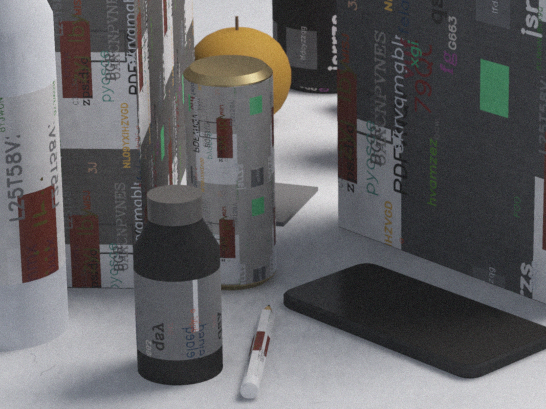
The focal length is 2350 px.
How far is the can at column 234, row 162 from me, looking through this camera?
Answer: 1.38 m
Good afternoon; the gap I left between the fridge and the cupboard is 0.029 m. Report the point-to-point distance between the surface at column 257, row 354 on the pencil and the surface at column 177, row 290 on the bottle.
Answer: 0.07 m
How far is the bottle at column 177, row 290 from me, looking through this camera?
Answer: 1.26 m
